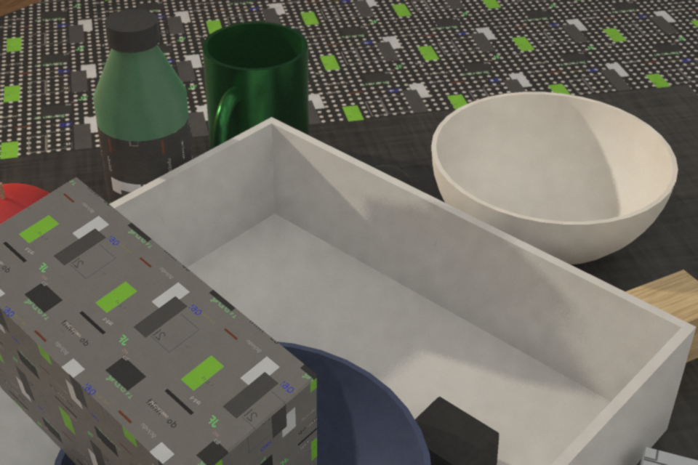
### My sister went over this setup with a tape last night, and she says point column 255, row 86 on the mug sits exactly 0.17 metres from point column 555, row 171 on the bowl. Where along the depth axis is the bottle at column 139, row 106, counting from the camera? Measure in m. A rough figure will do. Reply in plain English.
Seen from the camera, the bottle at column 139, row 106 lies at a depth of 0.47 metres.

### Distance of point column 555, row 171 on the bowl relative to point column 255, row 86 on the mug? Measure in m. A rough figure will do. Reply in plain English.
As the crow flies, point column 255, row 86 on the mug to point column 555, row 171 on the bowl is 0.17 metres.

